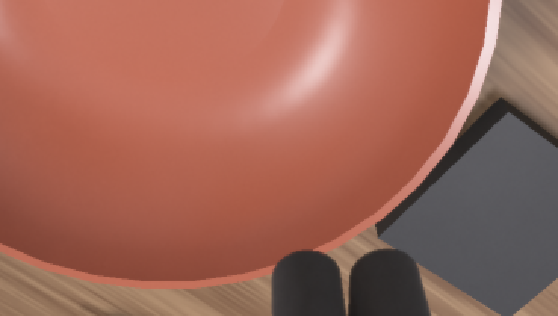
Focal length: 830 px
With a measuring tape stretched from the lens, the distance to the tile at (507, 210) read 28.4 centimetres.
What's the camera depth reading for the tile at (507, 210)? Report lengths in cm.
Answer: 28.4
